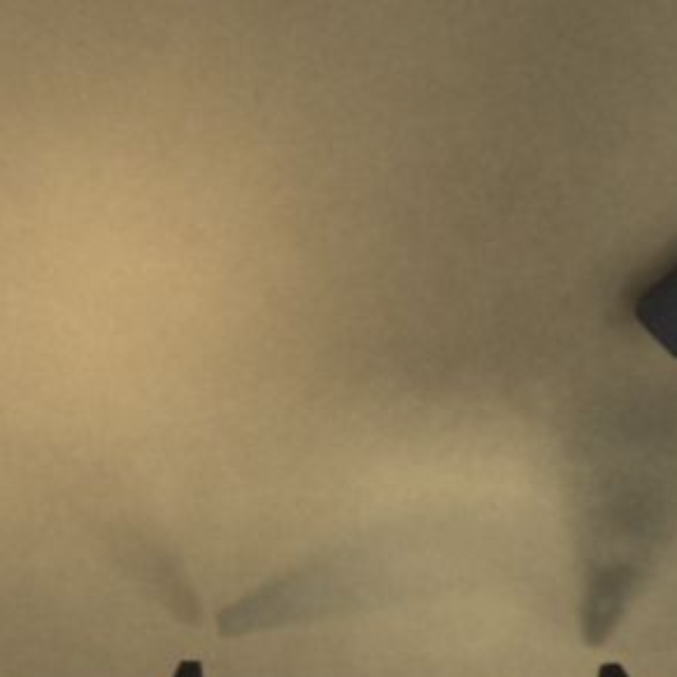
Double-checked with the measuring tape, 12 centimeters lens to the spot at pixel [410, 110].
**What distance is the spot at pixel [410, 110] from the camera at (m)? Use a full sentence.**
The camera is separated from the spot at pixel [410, 110] by 0.12 metres.

